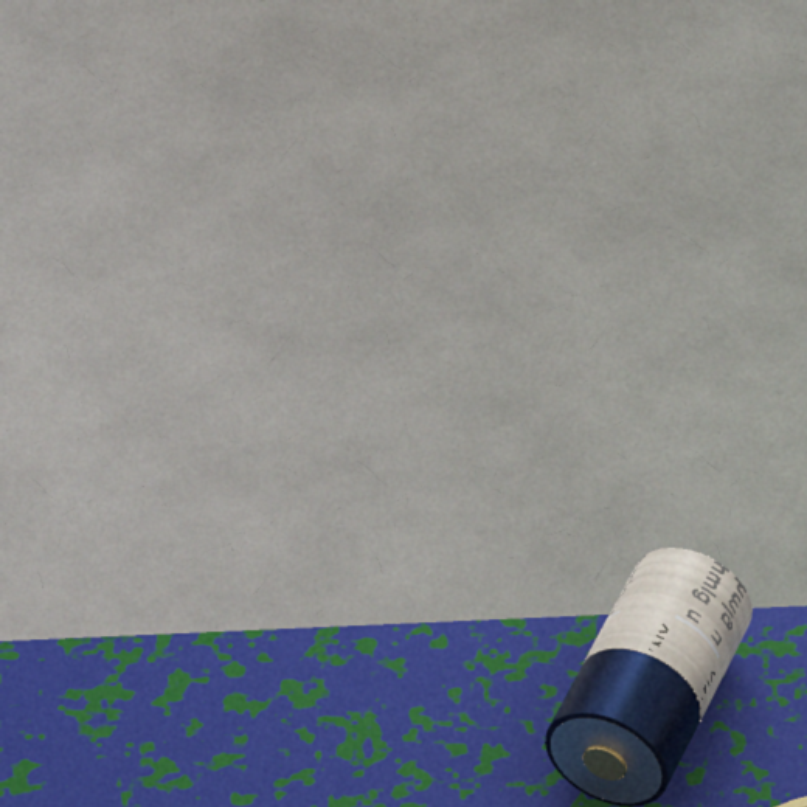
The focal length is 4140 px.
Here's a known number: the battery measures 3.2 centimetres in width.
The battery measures 3.2 centimetres across.
